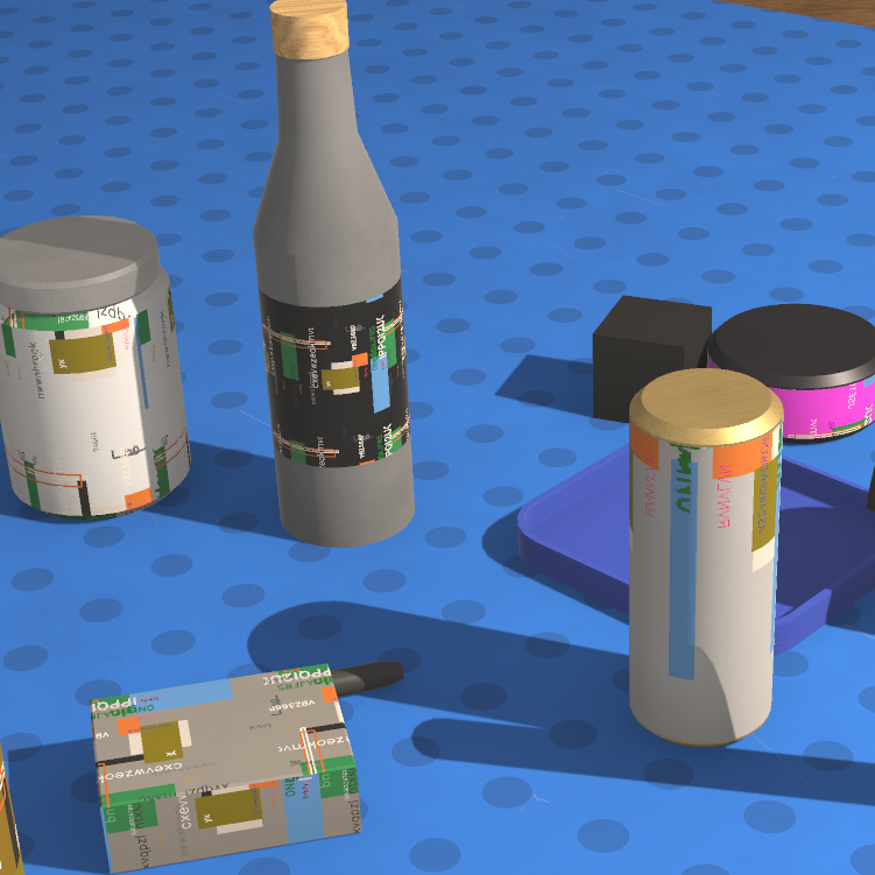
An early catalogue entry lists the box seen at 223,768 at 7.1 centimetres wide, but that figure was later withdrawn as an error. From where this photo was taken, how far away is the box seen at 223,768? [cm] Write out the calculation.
Physical size ≈ 8.8 cm
Endpoints: (98, 787), (351, 748)
Apparent size = √((351 - 98)² + (787 - 748)²) = 256 px
Focal length ≈ 2090 px
Depth = focal length · physical size / apparent size = 2090 · 8.8 / 256 = 71.8 cm
